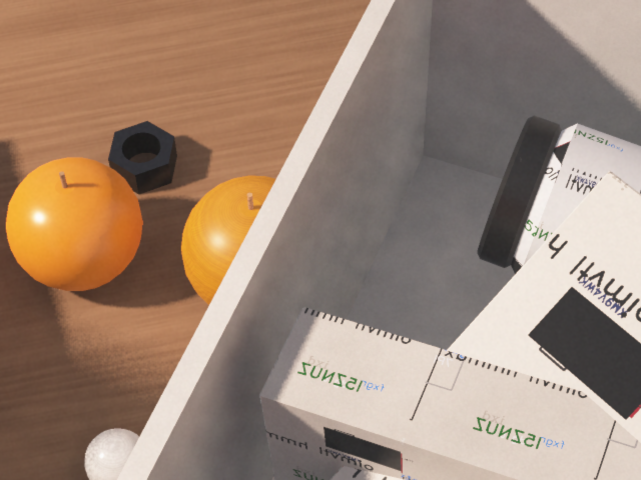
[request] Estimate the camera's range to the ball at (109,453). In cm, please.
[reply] 66.8 centimeters.
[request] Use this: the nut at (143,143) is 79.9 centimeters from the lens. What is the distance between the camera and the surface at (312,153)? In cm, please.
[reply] 58.5 centimeters.
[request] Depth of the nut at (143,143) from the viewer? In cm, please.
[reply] 79.9 centimeters.
